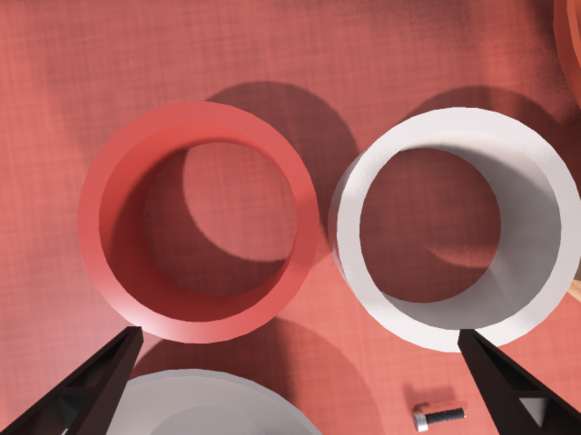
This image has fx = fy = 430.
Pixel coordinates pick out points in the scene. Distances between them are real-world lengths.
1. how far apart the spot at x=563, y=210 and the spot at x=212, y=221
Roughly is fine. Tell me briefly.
About 15 centimetres apart.
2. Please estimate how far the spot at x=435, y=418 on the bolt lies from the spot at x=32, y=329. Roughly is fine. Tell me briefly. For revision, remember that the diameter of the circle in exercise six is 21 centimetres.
My estimate is 20 centimetres.
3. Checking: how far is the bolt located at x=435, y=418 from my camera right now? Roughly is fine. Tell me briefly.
21 centimetres or so.
